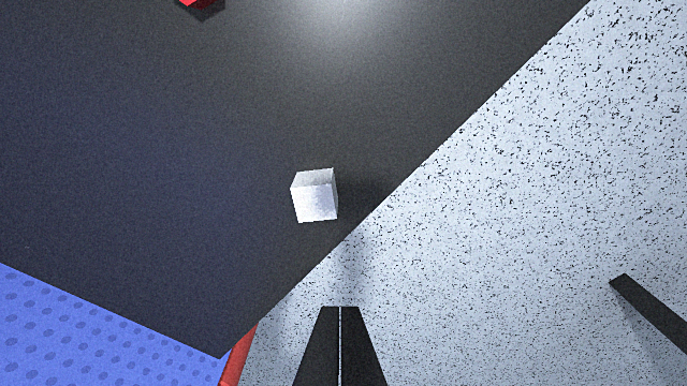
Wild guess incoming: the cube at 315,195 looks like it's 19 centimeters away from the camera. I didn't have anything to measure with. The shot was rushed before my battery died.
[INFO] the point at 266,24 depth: 20.9 centimeters.
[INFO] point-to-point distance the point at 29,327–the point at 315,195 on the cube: 37 centimeters.
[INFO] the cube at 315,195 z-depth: 23.6 centimeters.
